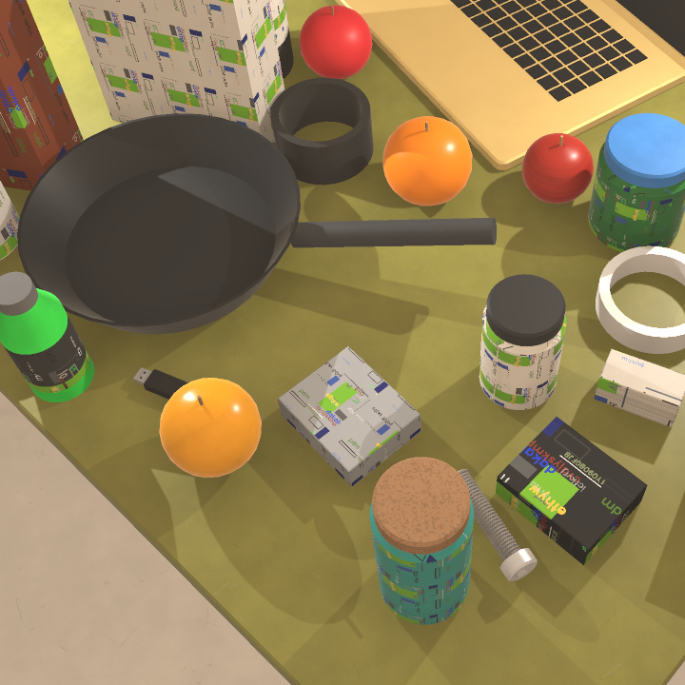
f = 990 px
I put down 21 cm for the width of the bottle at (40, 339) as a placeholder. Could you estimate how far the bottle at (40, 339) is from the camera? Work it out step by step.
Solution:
Real span ≈ 5.0 cm
Edges: (8, 352), (69, 319)
Span in pixels = √((69 - 8)² + (352 - 319)²) = 69 px
Distance from the camera = focal length · real span / span in pixels = 990 · 5.0 / 69 = 71.7 cm
